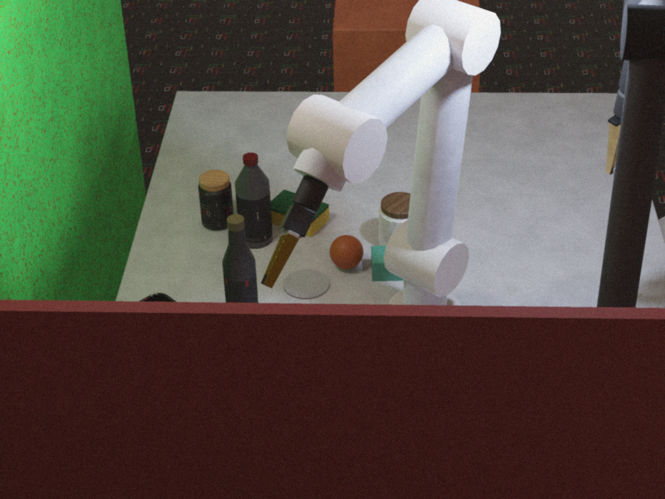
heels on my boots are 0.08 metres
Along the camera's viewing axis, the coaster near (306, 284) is 2.38 metres out.
